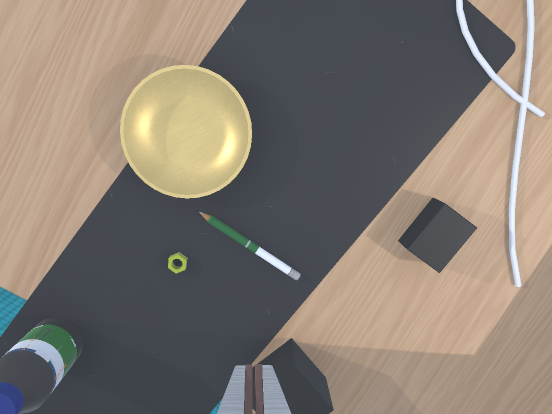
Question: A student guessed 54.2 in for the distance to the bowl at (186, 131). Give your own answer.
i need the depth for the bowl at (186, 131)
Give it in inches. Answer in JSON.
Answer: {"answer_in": 16.8}

